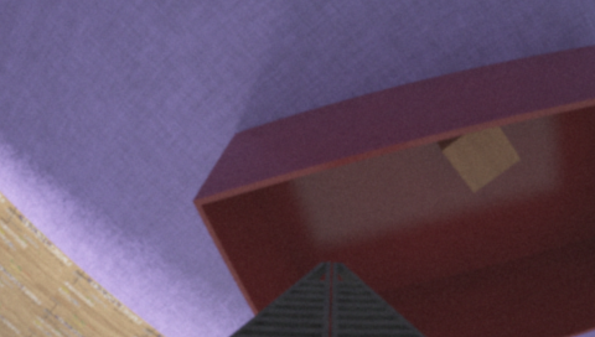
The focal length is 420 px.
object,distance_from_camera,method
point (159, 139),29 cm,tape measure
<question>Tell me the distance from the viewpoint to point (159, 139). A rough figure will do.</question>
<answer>29 cm</answer>
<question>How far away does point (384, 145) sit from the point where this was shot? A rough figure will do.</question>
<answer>about 18 cm</answer>
